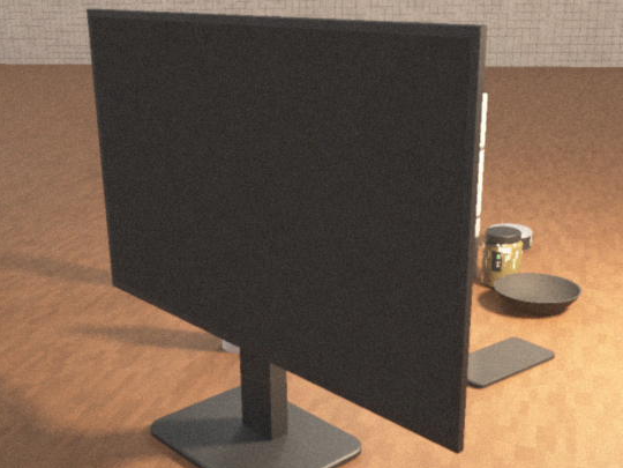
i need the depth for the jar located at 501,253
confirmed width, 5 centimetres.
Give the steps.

True span ~ 5.0 cm (given)
Endpoints: (482, 256), (521, 258)
Apparent span = sqrt((521 - 482)**2 + (258 - 256)**2) = 39 px
Focal length ~ 870 px
Distance from the camera = focal length * true span / apparent span = 870 * 5.0 / 39 = 111.5 cm
